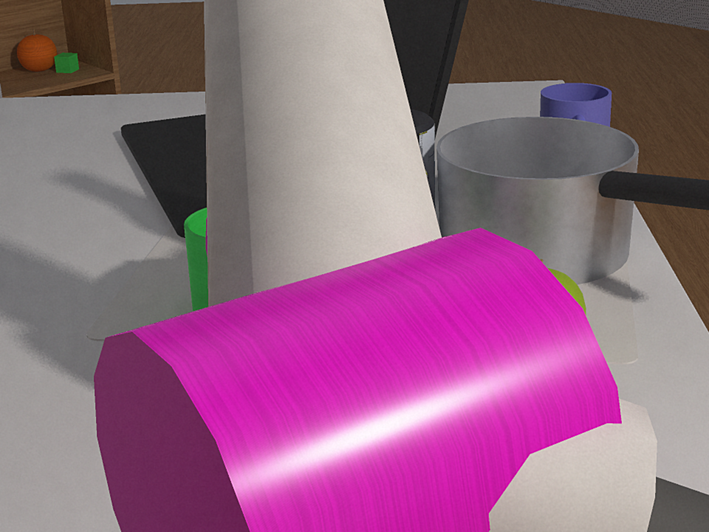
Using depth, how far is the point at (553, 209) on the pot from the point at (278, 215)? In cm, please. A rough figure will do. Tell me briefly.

Somewhere around 63cm.

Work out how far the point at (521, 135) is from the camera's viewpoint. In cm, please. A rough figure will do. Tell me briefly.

It's 109cm away.

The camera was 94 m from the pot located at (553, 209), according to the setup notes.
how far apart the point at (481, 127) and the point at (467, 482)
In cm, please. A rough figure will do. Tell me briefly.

roughly 82cm

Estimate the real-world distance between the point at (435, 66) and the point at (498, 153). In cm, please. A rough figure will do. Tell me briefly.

They're about 11cm apart.

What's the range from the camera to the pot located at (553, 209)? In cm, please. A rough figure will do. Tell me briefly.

It looks closer to 94cm, so I'd double-check that 94 m.

